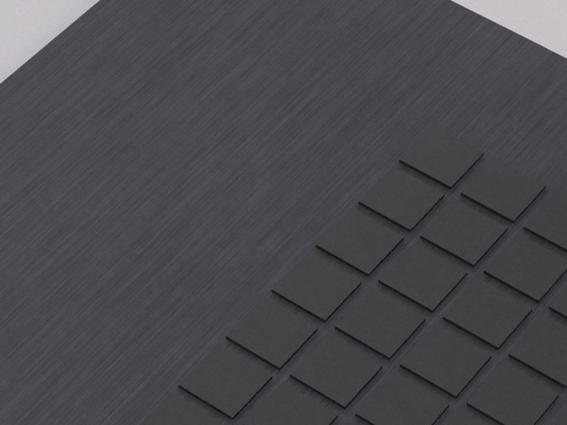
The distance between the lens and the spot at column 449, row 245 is 0.582 metres.
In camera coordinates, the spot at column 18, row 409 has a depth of 0.54 metres.
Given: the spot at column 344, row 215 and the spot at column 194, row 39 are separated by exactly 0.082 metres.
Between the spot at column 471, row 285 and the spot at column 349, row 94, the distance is 0.079 metres.
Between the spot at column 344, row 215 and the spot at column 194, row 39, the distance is 0.082 metres.
